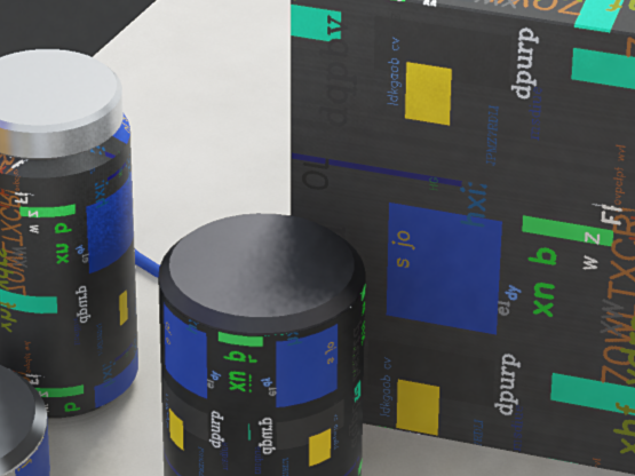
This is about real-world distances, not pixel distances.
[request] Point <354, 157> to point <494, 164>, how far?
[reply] 5.4 centimeters
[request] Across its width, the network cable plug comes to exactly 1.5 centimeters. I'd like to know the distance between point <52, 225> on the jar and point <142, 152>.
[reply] 22.4 centimeters
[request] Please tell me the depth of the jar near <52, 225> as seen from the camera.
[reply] 108.8 centimeters
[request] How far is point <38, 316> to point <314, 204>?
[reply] 11.5 centimeters
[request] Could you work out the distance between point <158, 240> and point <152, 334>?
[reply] 6.9 centimeters
